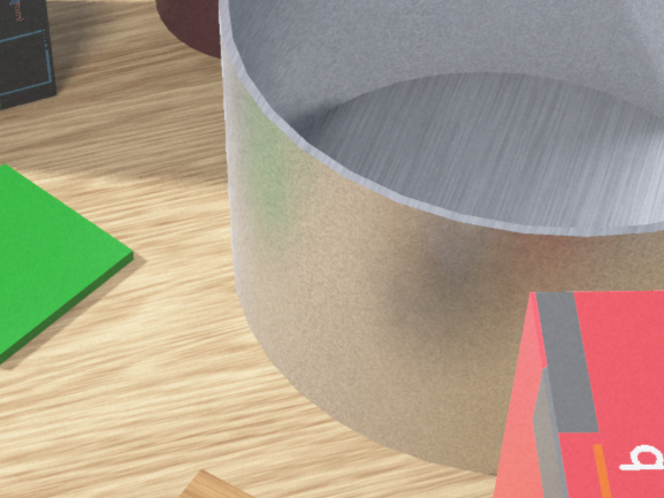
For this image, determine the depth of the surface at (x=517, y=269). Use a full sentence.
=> The distance between the lens and the surface at (x=517, y=269) is 19 inches.
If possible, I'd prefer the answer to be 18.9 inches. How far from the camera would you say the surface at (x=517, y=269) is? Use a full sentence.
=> Seen from the camera, the surface at (x=517, y=269) lies at a depth of 19 inches.
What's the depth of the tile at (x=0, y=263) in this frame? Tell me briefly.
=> The tile at (x=0, y=263) sits 23.8 inches from the camera.
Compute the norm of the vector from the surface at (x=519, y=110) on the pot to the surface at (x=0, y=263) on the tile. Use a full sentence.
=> The 3D distance between the surface at (x=519, y=110) on the pot and the surface at (x=0, y=263) on the tile comes to 8.2 inches.
